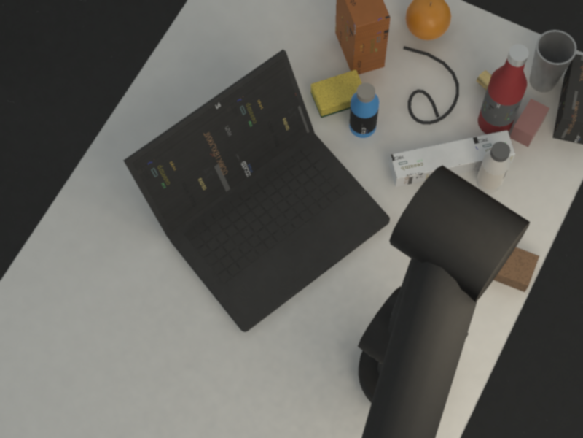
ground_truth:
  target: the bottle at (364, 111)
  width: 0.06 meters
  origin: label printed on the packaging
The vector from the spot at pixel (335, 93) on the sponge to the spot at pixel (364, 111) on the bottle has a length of 0.14 meters.
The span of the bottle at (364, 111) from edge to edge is 0.06 meters.
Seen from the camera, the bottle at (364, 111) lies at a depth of 2.31 meters.
